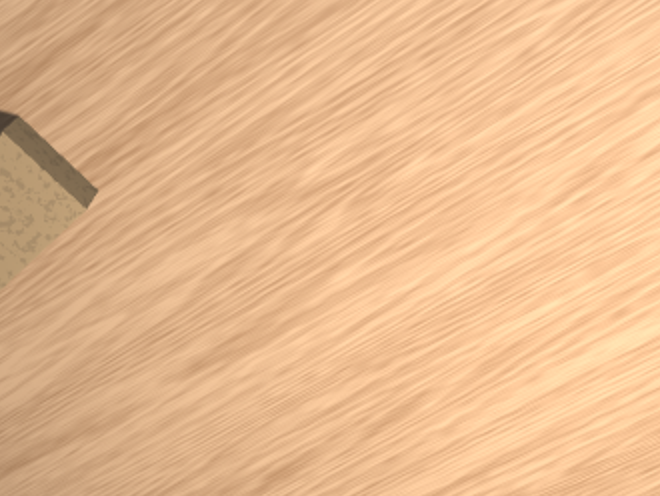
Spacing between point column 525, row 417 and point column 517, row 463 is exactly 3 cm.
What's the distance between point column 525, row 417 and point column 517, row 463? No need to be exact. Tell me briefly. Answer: 3 cm
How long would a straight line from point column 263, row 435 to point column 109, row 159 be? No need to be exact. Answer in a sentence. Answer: I get 16 cm.
